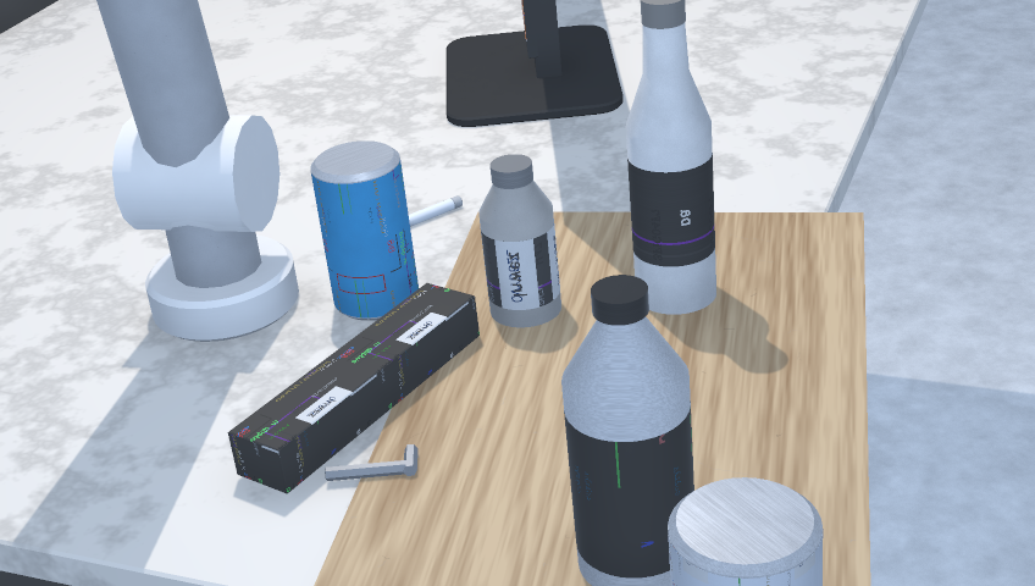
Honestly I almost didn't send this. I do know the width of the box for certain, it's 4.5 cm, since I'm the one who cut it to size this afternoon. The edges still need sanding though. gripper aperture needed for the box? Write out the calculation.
Actual size ≈ 4.5 cm (given)
Answer: 4.5 cm
